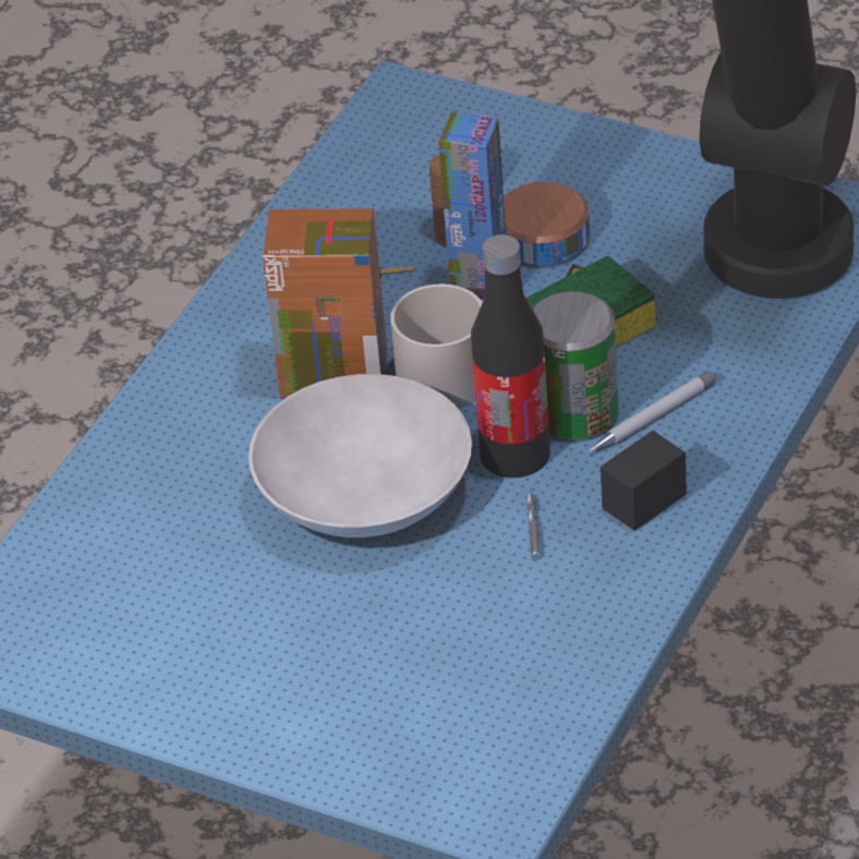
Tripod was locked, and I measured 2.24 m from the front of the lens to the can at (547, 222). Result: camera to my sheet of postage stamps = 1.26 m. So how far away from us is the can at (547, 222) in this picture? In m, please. No need to estimate: it's 2.24 m.
